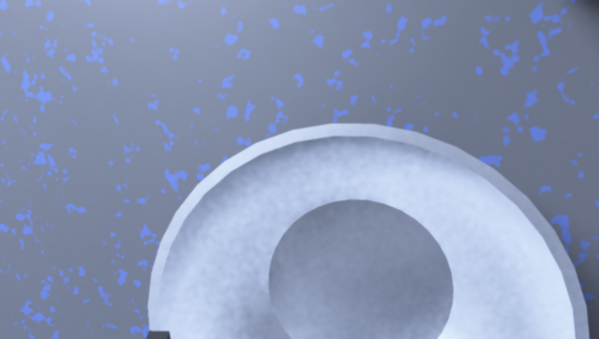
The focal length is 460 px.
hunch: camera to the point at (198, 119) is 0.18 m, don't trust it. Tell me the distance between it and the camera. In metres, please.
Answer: 0.16
